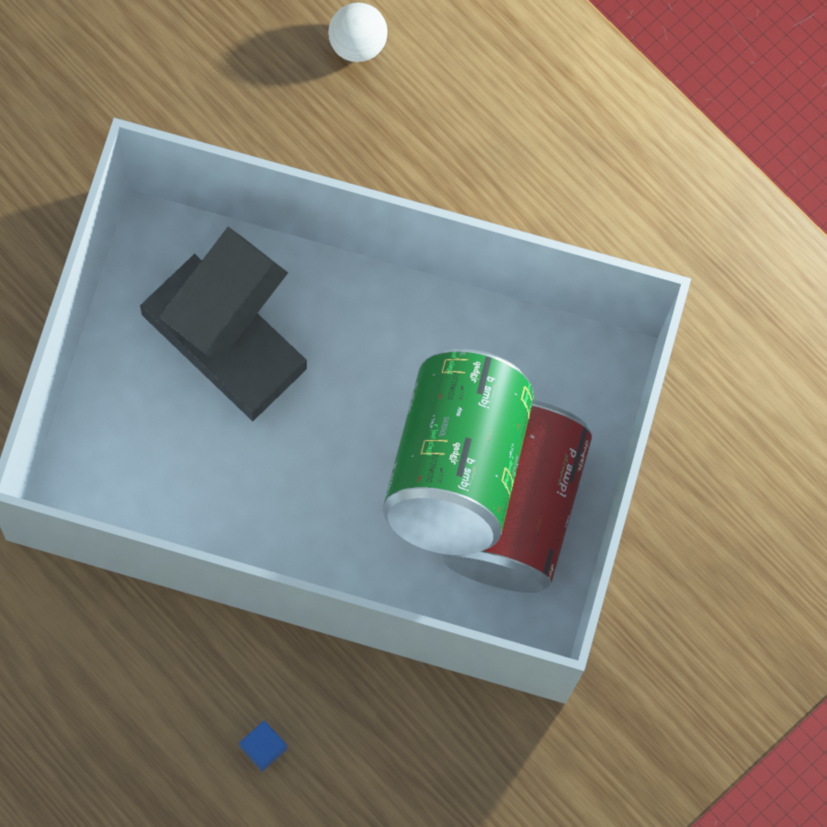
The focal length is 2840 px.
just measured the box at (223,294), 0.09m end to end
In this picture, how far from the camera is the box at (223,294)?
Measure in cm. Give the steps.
Real size = 9.0 cm (given)
Edge pixels: (188, 340), (258, 249)
Size in pixels = sqrt((258 - 188)^2 + (340 - 249)^2) = 115 px
Depth = focal length * real size / size in pixels = 2840 * 9.0 / 115 = 222.3 cm
